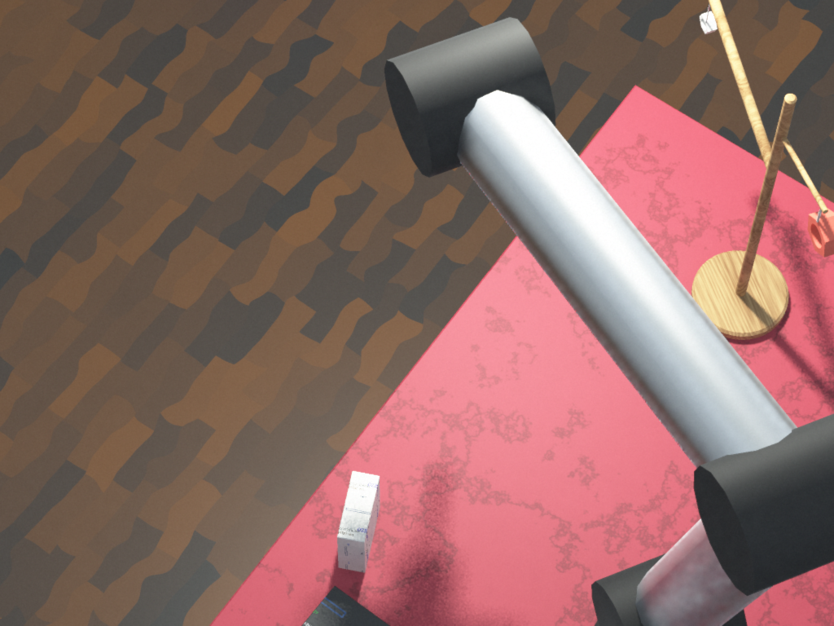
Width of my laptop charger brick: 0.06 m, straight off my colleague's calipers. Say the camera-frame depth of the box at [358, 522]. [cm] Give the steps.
Actual size ≈ 3.5 cm
Opposite edges: (341, 518), (374, 525)
Size in pixels = √((374 - 341)² + (525 - 518)²) = 34 px
Focal length ≈ 2630 px
Depth = focal length × actual size / size in pixels = 2630 × 3.5 / 34 = 270.7 cm
